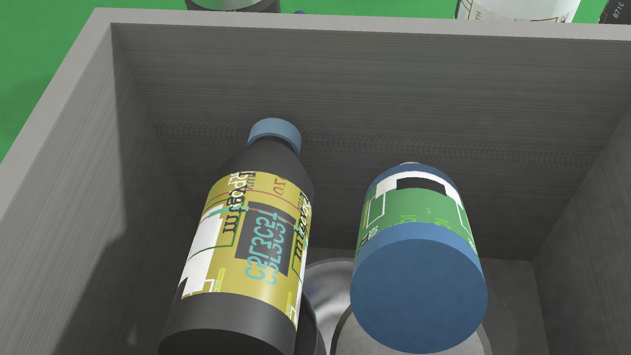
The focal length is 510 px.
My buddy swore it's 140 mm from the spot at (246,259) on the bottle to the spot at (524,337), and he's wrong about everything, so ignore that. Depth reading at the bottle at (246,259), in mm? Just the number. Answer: 203
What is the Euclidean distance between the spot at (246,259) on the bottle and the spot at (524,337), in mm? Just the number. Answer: 263
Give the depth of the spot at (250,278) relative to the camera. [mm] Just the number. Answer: 198
